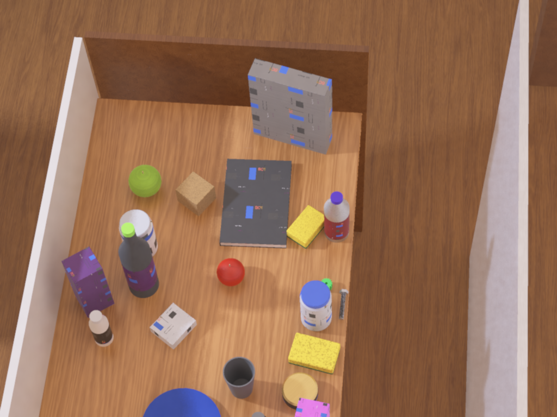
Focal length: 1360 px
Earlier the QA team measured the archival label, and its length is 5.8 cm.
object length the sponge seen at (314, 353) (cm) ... 11
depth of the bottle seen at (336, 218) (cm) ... 330
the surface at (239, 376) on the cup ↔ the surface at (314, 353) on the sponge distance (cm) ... 19
